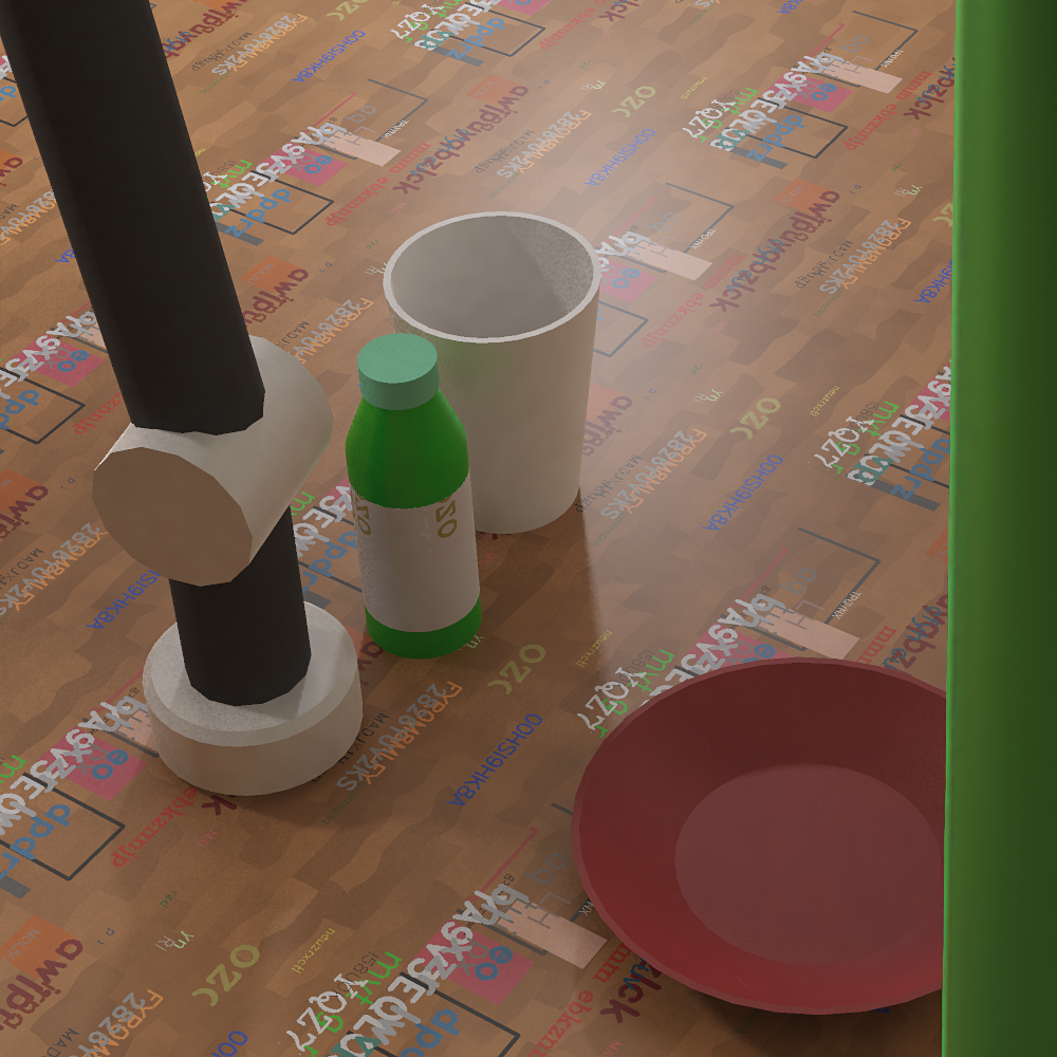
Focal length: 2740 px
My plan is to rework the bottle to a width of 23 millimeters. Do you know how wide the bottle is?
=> 46 millimeters.
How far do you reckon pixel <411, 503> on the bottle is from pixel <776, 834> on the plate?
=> 185 millimeters.
